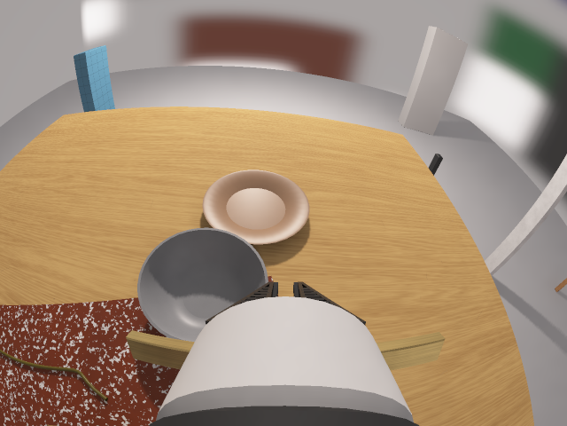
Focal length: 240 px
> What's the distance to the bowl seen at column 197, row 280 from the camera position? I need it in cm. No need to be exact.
Approximately 27 centimetres.
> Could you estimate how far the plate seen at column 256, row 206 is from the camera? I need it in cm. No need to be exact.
Approximately 37 centimetres.
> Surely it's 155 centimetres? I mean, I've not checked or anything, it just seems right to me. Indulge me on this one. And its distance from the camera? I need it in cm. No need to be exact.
Approximately 37 centimetres.
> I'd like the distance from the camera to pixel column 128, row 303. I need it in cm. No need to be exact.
Approximately 23 centimetres.
